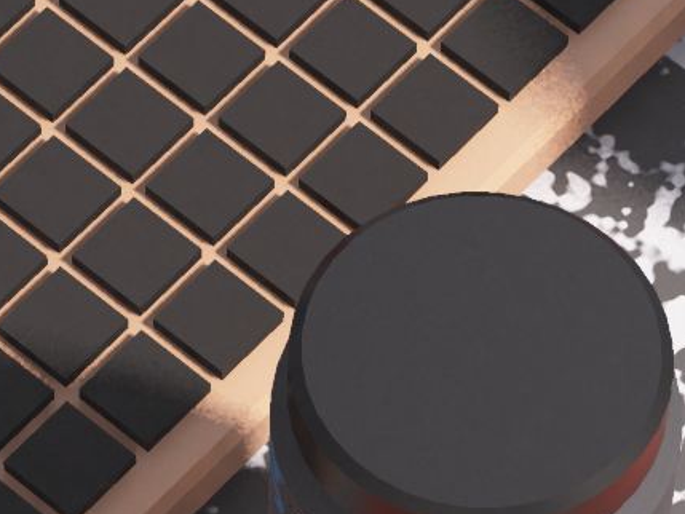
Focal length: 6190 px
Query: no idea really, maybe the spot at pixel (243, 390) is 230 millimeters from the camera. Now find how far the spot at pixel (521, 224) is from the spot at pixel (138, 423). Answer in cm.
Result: around 12.4 cm
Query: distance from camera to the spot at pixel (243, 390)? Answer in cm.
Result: around 106.4 cm
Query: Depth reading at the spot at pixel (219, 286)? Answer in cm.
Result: around 107.1 cm
